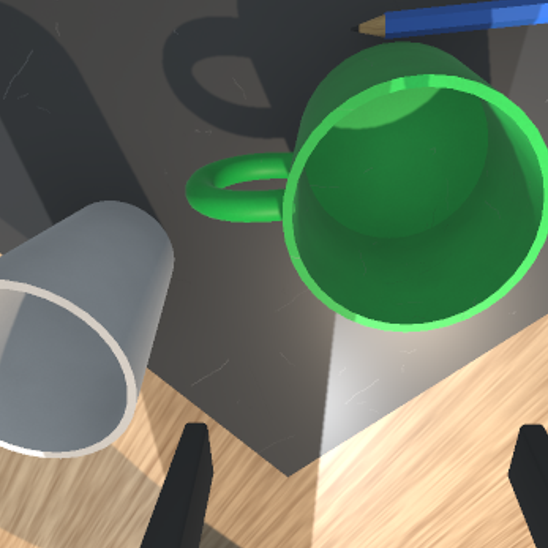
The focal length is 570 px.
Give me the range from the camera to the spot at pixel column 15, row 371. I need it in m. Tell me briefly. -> 0.221 metres from the camera.
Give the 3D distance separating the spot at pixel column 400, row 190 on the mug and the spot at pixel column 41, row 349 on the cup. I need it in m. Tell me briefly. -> 0.162 metres or so.
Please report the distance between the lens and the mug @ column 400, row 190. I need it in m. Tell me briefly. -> Looks like 0.241 metres.
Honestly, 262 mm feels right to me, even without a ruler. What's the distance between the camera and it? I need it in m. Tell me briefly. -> Roughly 0.241 metres from the viewpoint.
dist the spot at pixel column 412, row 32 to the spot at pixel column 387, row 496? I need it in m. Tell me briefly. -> Just about 0.252 metres.
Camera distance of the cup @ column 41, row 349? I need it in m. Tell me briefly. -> 0.235 metres.
